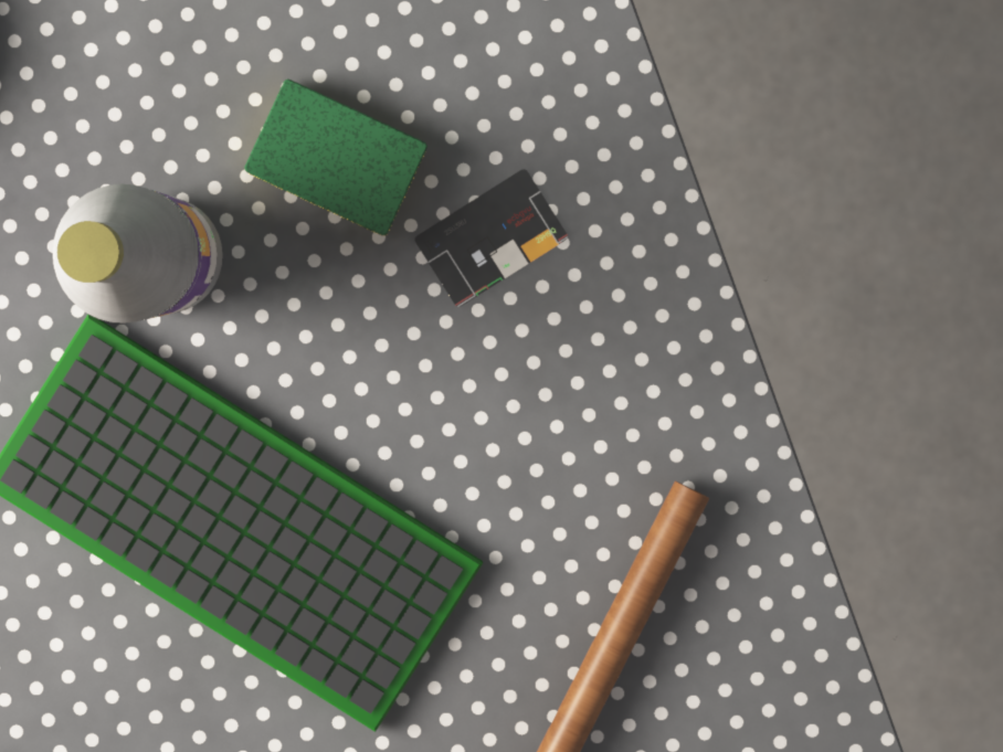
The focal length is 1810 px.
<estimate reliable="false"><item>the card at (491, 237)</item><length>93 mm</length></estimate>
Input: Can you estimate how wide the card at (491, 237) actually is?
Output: about 53 mm
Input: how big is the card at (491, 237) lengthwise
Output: about 84 mm
